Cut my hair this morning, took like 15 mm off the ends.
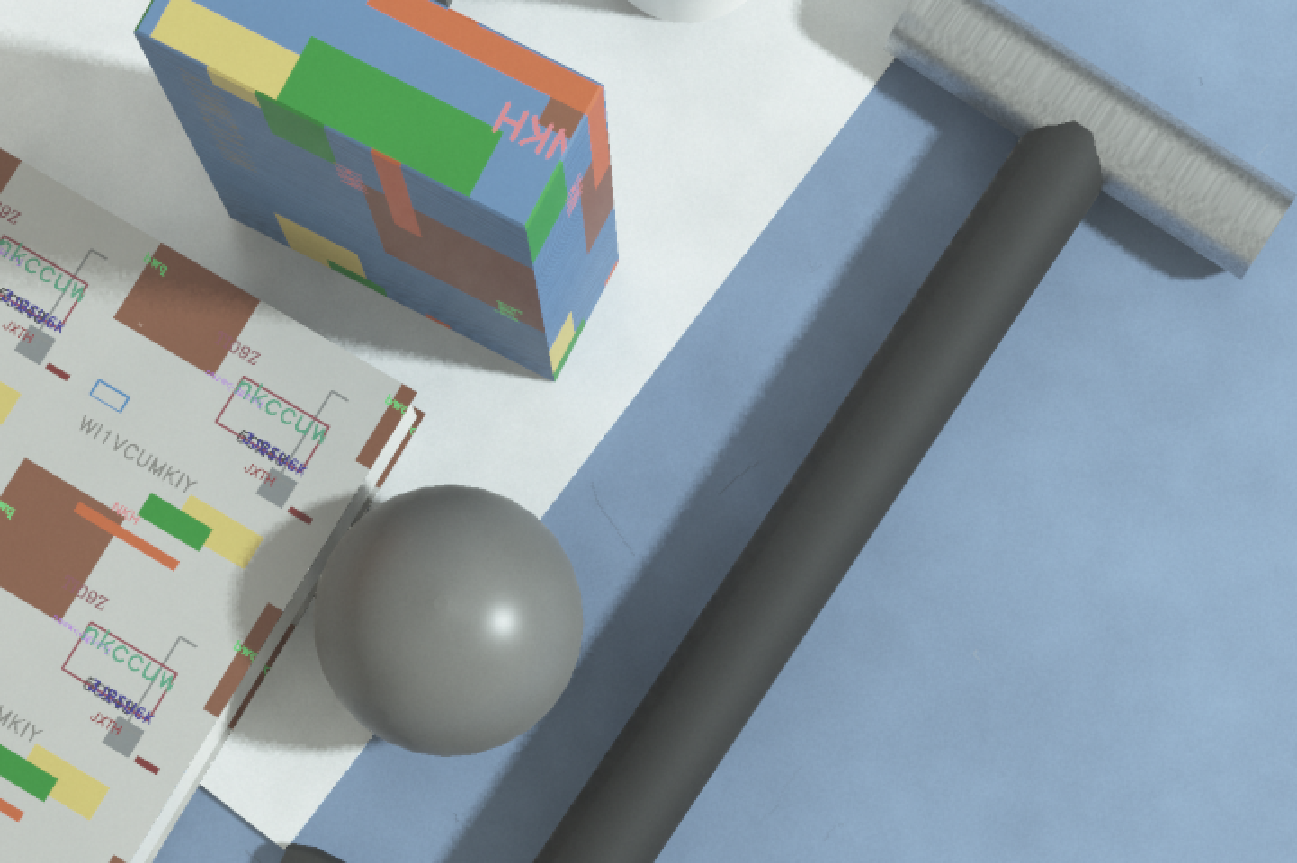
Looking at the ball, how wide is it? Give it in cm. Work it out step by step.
Depth ≈ 95.0 cm
Endpoints: (353, 525), (543, 714)
Apparent size = √((543 − 353)² + (714 − 525)²) = 268 px
Focal length ≈ 3910 px
Physical size = depth × apparent size ÷ focal length = 95.0 × 268 ÷ 3910 = 6.5 cm
